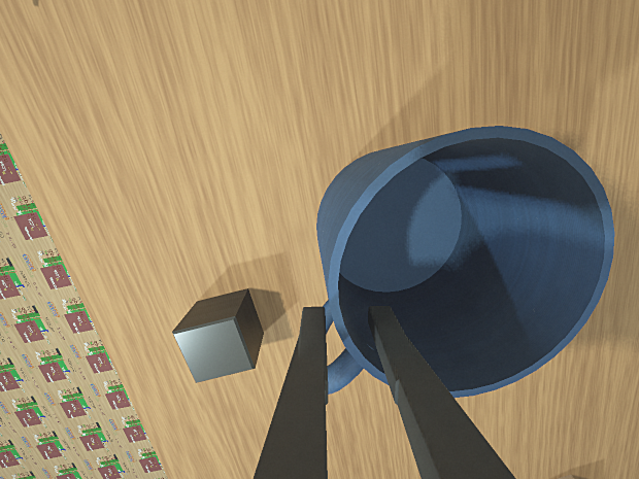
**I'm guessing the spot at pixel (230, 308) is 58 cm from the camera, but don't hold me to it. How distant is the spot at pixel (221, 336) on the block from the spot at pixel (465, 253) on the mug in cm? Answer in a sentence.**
Measured in 3D, the distance from the spot at pixel (465, 253) on the mug to the spot at pixel (221, 336) on the block is 14 cm.

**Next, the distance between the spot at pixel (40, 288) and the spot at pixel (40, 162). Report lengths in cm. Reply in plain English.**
Straight-line distance, the spot at pixel (40, 288) to the spot at pixel (40, 162): 123.1 cm.

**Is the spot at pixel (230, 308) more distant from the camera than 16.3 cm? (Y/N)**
N

